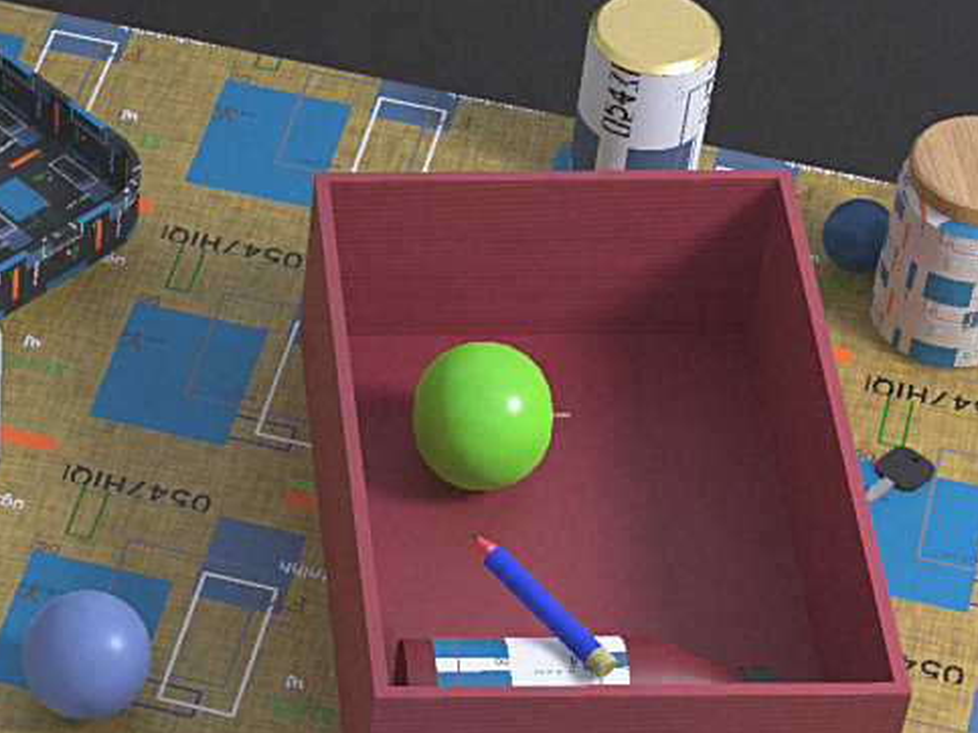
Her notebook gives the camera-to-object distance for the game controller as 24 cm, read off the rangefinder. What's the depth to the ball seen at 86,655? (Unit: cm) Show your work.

Physical size ~ 6.5 cm
Opposite edges: (23, 655), (150, 655)
Apparent size = 150 - 23 = 127 px
Focal length ~ 4190 px
Distance = focal length * physical size / apparent size = 4190 * 6.5 / 127 = 214.4 cm
